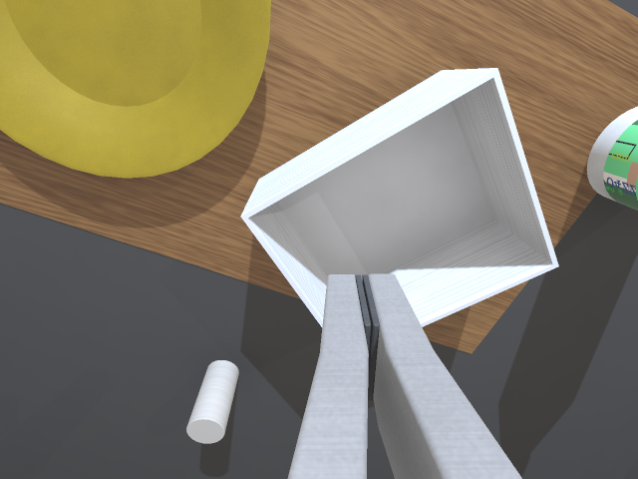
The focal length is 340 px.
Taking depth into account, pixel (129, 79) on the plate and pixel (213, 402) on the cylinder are 23.4 cm apart.
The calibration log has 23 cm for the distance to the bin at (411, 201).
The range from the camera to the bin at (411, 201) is 23 cm.
